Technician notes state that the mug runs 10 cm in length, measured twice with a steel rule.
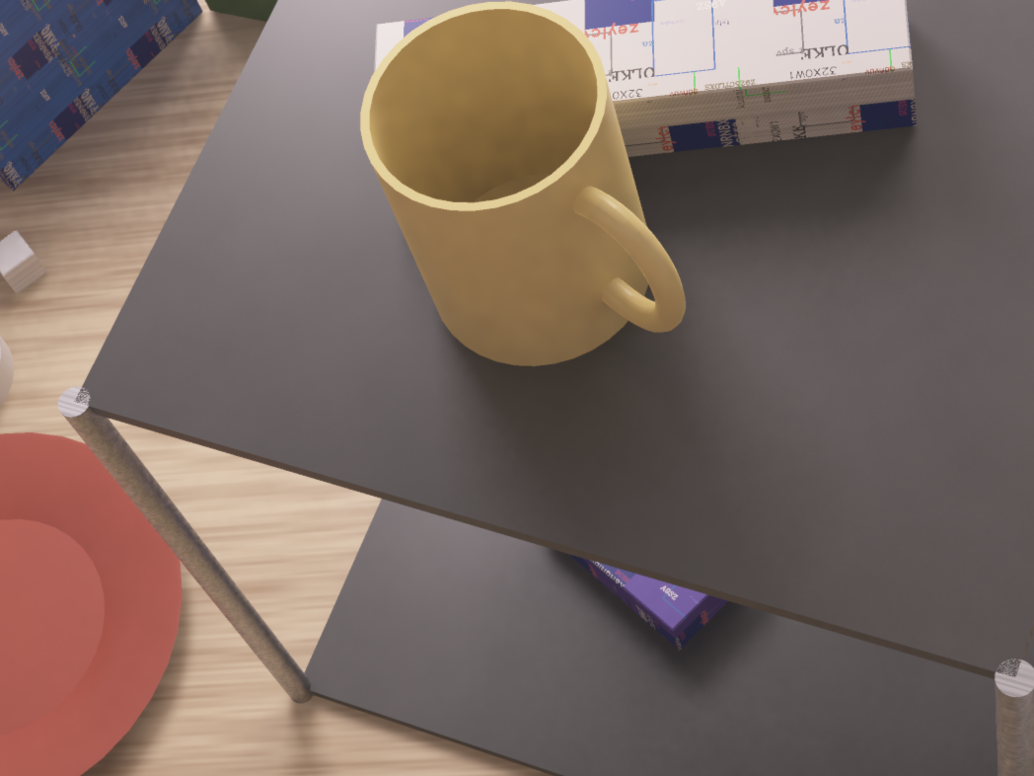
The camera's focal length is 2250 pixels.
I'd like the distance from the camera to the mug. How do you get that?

True span ≈ 10.0 cm (from the question)
Endpoints: (449, 11), (574, 357)
Span in pixels = √((574 - 449)² + (357 - 11)²) = 368 px
Depth = focal length · true span / span in pixels = 2250 · 10.0 / 368 = 61.1 cm
